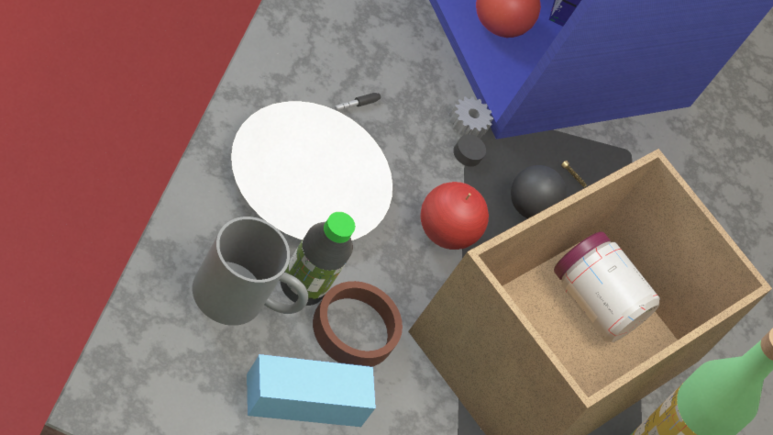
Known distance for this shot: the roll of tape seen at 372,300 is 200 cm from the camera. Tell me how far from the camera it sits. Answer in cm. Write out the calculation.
Depth ≈ 200.0 cm, as given
Answer: 200.0 cm
